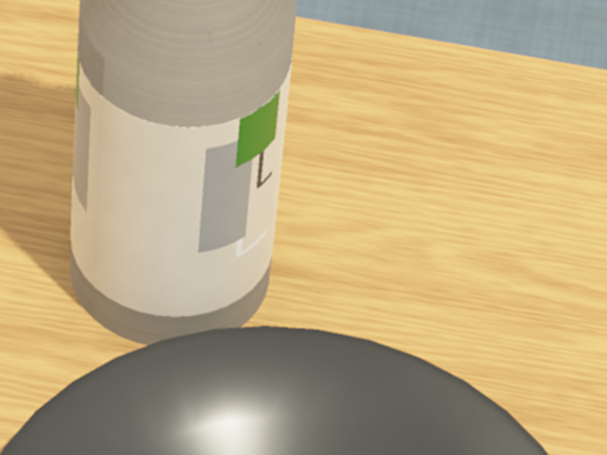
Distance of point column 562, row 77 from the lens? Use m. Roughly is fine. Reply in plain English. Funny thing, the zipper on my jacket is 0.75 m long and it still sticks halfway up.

1.13 m, roughly.

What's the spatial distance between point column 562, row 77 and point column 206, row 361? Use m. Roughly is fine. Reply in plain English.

Straight line: 0.18 m.

